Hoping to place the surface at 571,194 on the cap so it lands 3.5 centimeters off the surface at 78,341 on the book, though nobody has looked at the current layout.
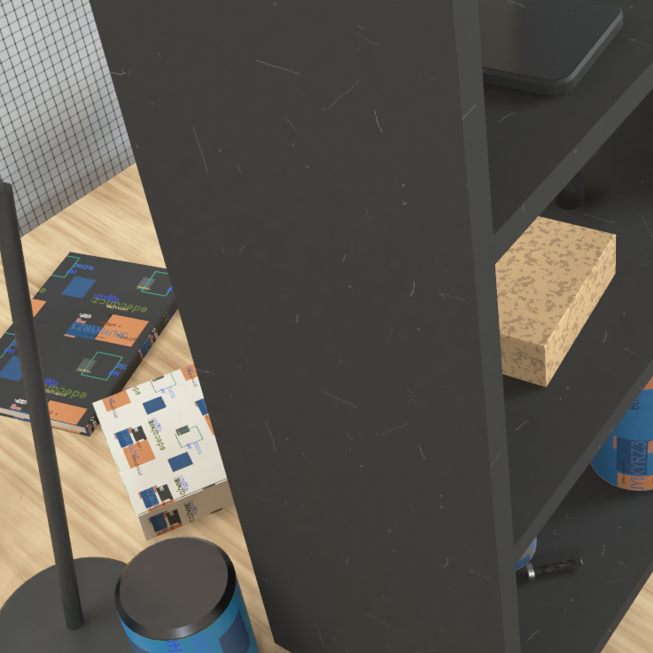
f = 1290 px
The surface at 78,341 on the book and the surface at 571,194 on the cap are 47.2 centimeters apart.
